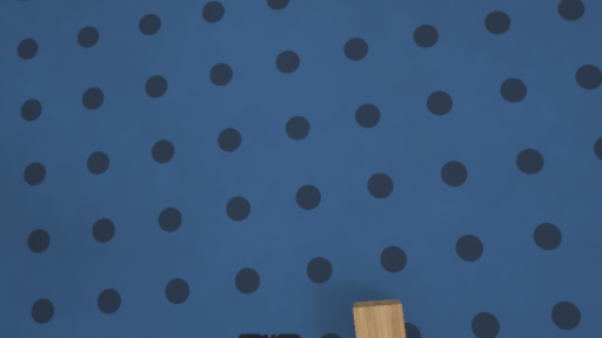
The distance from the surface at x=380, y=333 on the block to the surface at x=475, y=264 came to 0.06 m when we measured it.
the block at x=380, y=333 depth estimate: 0.24 m
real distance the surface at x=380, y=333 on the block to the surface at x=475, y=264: 0.06 m
